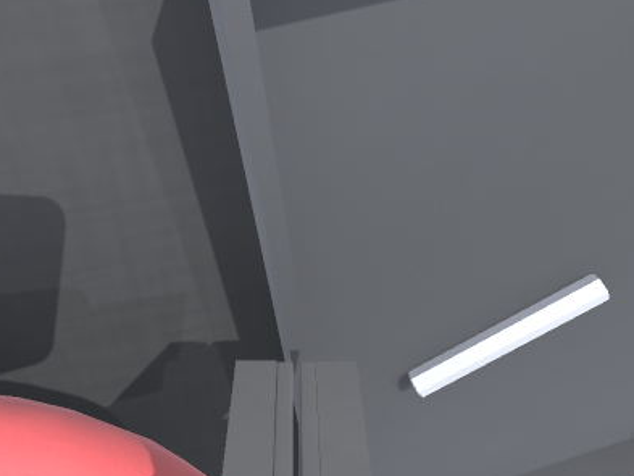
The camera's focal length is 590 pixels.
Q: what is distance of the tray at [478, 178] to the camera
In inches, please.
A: 4.2
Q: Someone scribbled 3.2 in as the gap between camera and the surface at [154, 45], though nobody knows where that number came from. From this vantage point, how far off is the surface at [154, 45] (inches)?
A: 3
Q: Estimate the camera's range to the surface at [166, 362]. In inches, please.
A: 4.8
